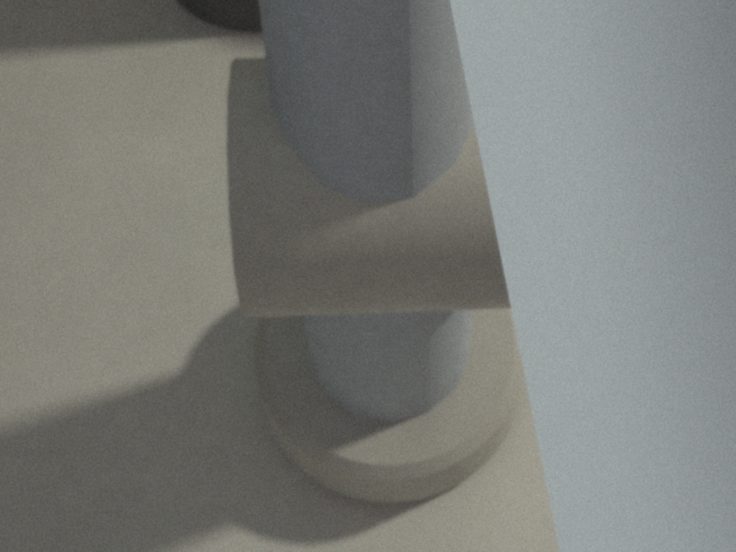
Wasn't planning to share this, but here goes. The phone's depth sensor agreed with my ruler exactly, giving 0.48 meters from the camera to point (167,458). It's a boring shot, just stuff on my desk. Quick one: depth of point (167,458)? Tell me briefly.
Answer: That's 0.48 meters.
